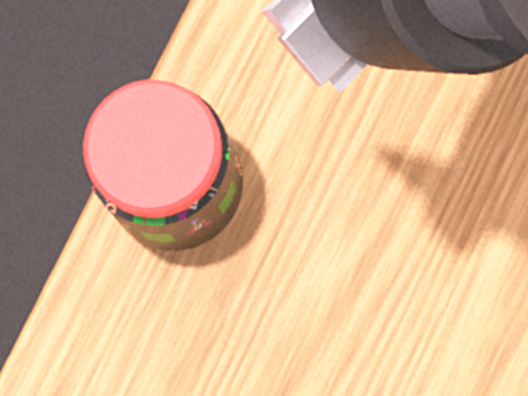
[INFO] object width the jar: 0.058m.
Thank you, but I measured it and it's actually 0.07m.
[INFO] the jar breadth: 0.07m.
